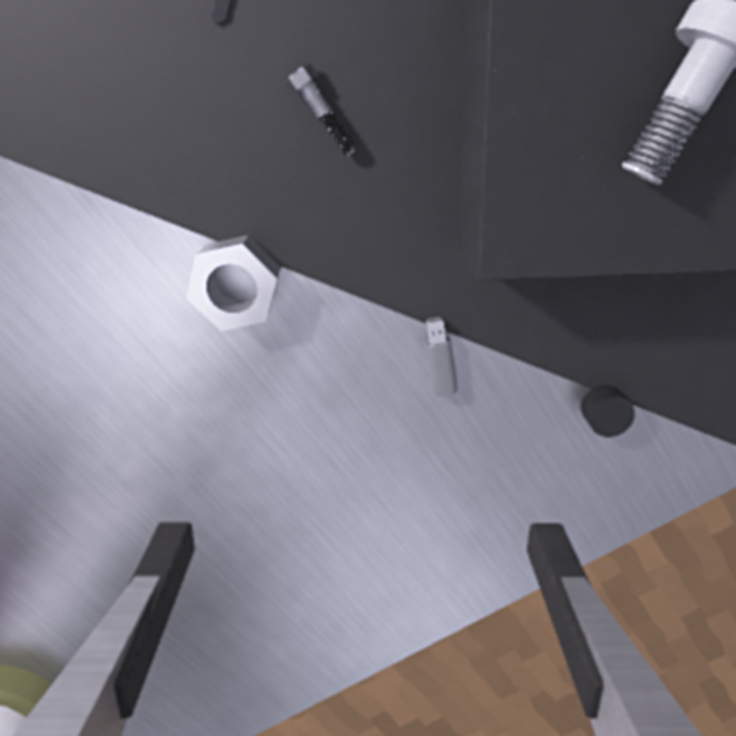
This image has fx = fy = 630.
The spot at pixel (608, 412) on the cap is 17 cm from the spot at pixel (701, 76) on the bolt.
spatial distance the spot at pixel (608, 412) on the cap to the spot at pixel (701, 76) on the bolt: 17 cm
